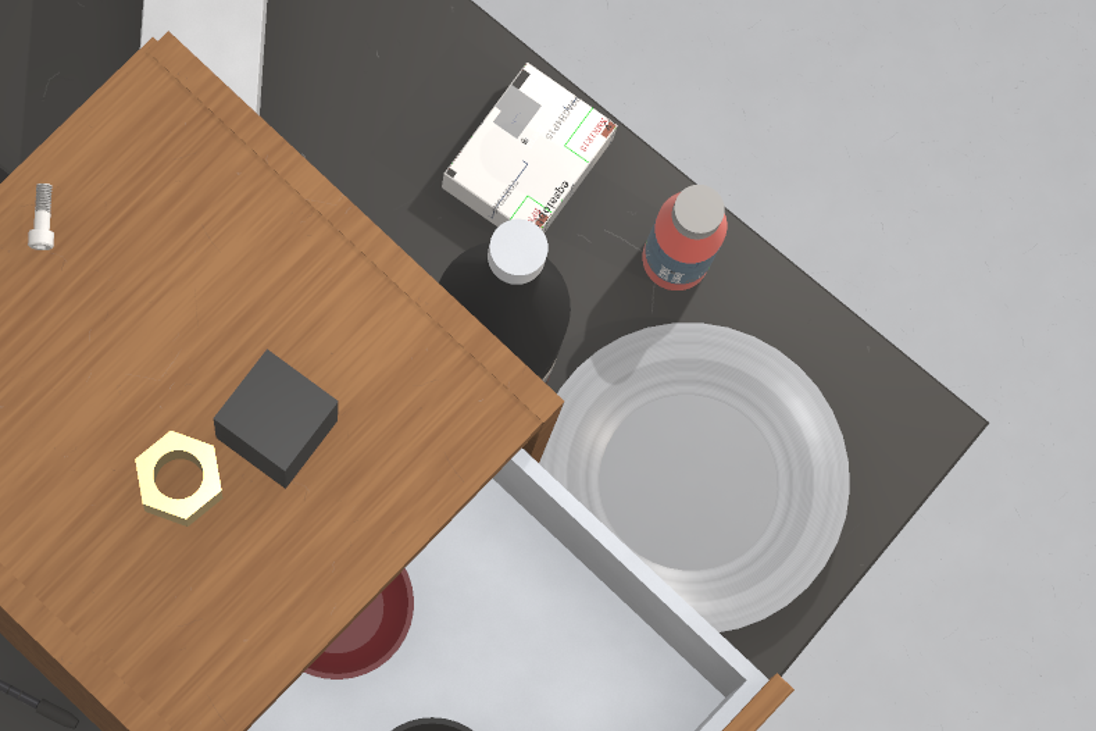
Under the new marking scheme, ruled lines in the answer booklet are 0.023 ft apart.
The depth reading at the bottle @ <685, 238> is 5.3 ft.
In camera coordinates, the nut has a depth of 4.3 ft.
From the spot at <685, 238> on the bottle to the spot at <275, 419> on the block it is 1.4 ft.
